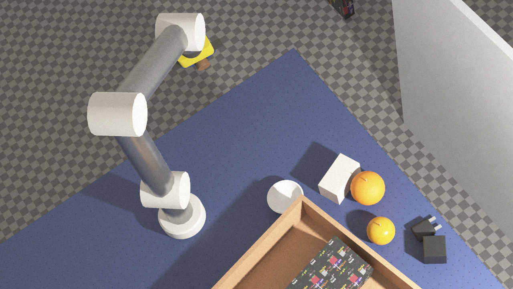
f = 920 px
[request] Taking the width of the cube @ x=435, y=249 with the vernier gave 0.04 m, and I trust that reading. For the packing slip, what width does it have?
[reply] 0.04 m wide.
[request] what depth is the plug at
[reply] 1.75 m.
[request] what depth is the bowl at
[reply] That's 1.86 m.
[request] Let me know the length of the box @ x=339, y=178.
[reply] 0.09 m.
